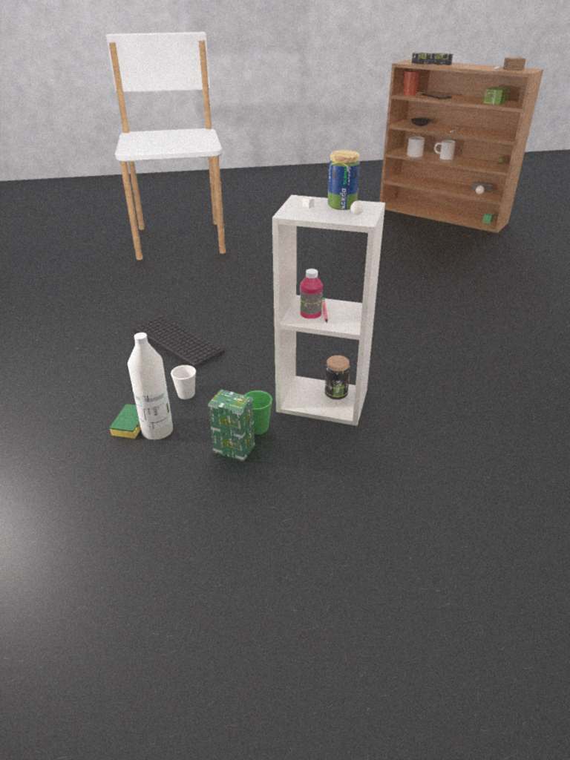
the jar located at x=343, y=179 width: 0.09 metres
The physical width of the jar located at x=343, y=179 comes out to 0.09 metres.
